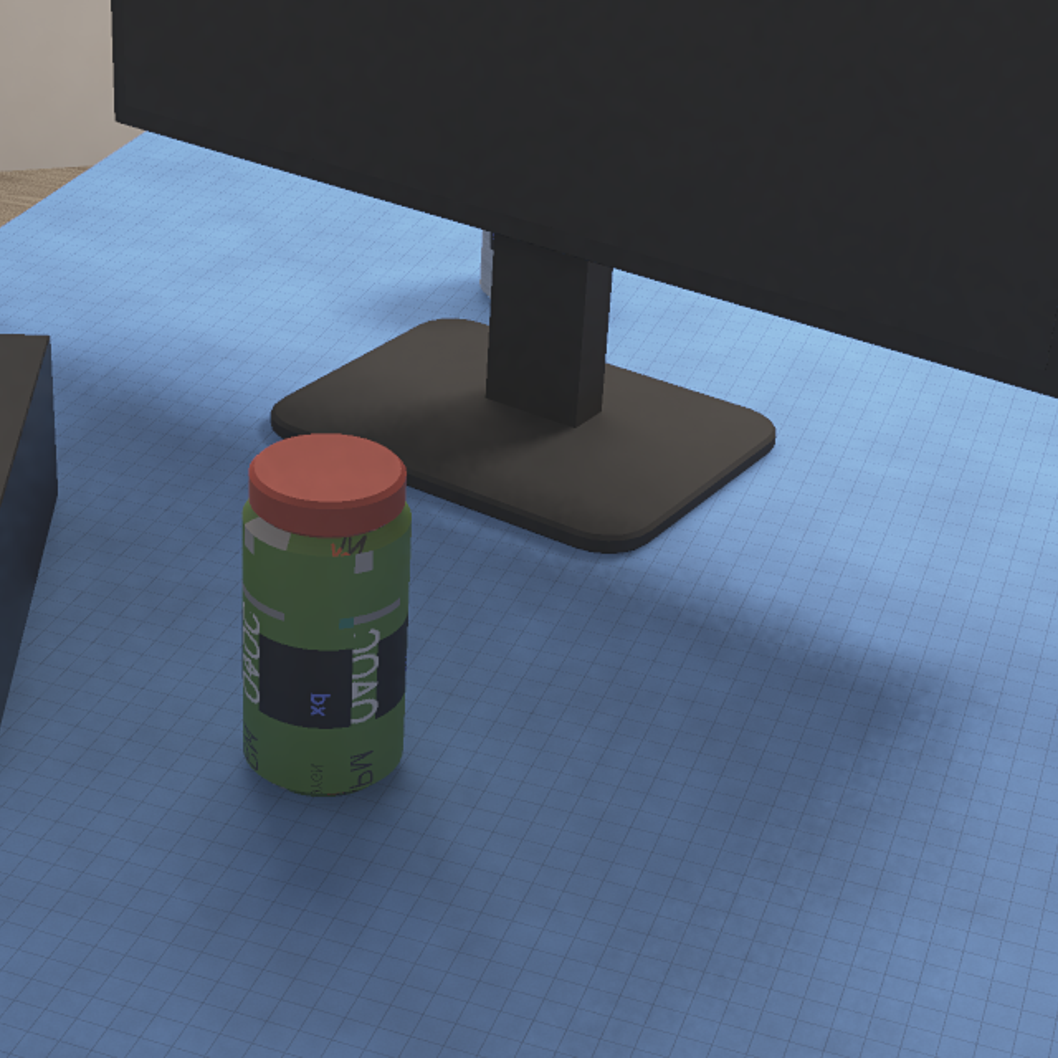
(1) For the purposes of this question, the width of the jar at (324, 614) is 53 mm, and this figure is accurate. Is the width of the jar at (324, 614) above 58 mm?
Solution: no
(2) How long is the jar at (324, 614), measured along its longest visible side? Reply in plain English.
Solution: The span of the jar at (324, 614) along its longest direction is 120 mm.
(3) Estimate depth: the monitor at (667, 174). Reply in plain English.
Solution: The monitor at (667, 174) is at a depth of 904 mm.
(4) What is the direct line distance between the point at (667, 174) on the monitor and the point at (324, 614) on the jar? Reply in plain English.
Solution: As the crow flies, the point at (667, 174) on the monitor to the point at (324, 614) on the jar is 280 mm.
